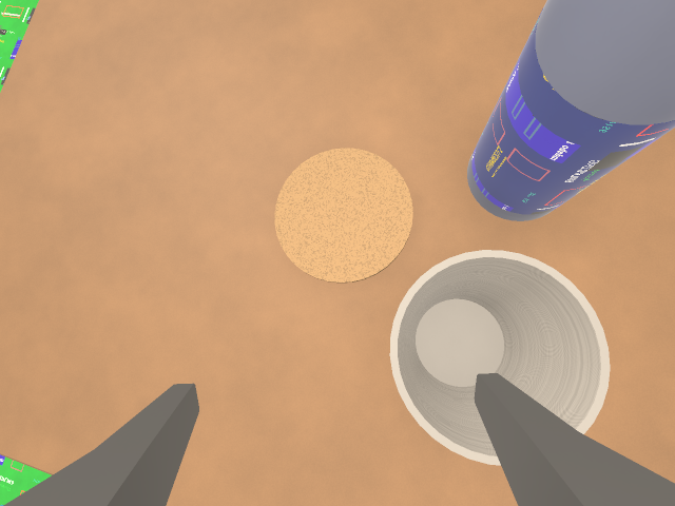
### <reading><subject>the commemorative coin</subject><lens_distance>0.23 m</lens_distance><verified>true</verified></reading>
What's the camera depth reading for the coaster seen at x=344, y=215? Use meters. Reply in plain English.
The z-distance from the camera to the coaster seen at x=344, y=215 is 0.242 m.

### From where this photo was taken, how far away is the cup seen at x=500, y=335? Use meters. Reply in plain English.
The camera sees the cup seen at x=500, y=335 at a depth of 0.216 m.

